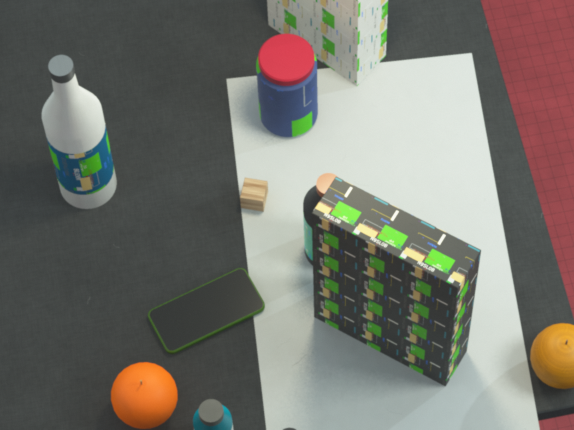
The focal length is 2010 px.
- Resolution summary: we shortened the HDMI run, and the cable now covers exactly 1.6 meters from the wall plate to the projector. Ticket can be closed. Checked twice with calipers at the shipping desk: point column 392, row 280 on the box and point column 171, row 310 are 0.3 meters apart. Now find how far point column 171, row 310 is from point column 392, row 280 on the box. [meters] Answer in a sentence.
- It's 0.3 meters.
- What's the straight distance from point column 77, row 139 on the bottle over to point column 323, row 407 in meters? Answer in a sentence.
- It comes to 0.4 meters.
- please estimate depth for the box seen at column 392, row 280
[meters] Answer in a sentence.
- The depth is 2 meters.
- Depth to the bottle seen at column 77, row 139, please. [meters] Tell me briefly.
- Depth: 2.1 meters.
